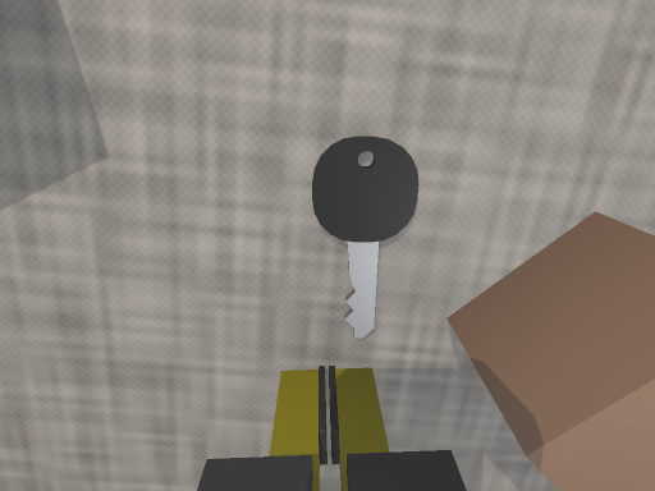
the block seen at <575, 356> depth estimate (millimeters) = 76
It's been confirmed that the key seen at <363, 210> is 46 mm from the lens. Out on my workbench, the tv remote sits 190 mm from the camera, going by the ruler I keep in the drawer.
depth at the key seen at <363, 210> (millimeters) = 46
